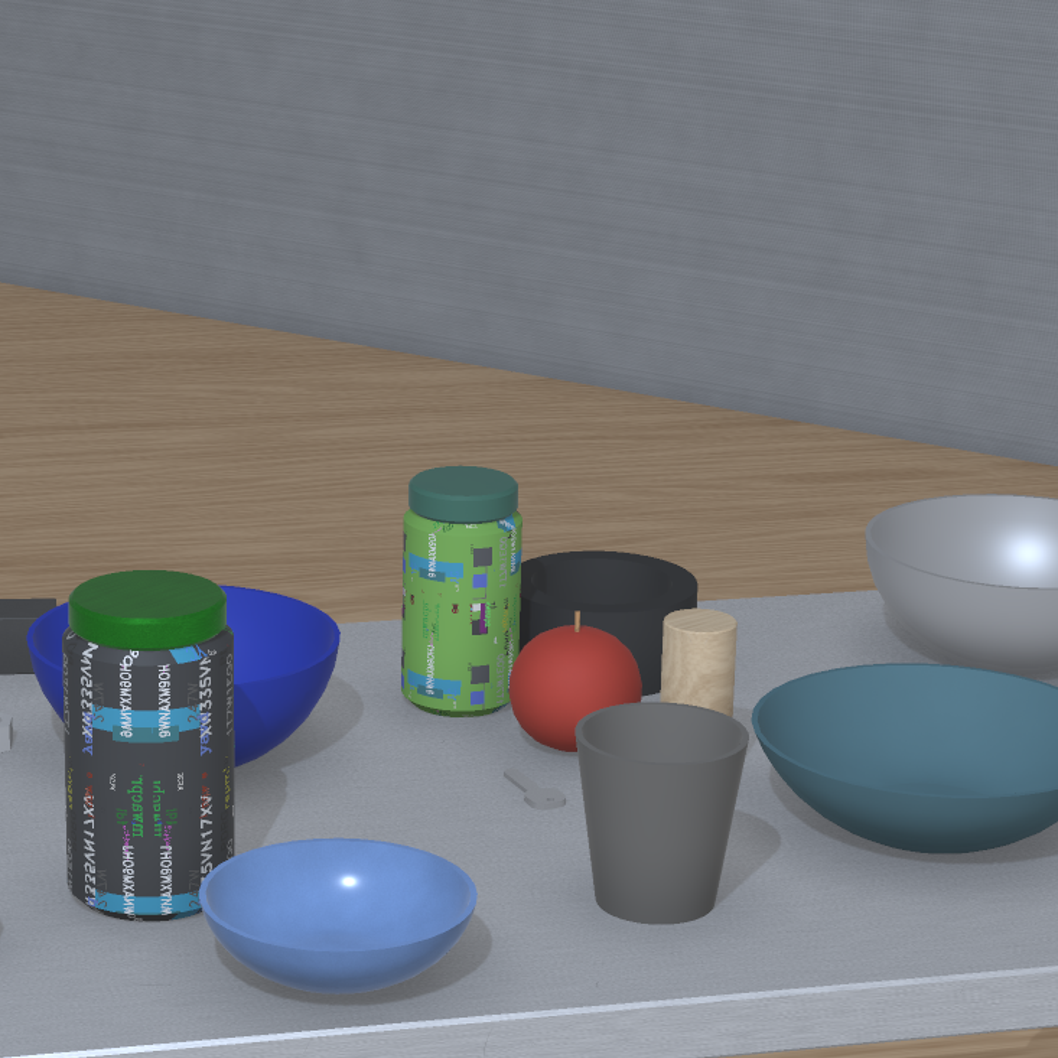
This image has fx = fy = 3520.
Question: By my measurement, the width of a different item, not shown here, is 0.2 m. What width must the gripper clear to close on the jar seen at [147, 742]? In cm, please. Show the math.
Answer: Distance from the camera ~ 156.7 cm
Opposite edges: (66, 746), (233, 745)
Span in pixels = sqrt((233 - 66)**2 + (746 - 745)**2) = 167 px
True span = distance from the camera * span in pixels / focal length = 156.7 * 167 / 3520 = 7.4 cm
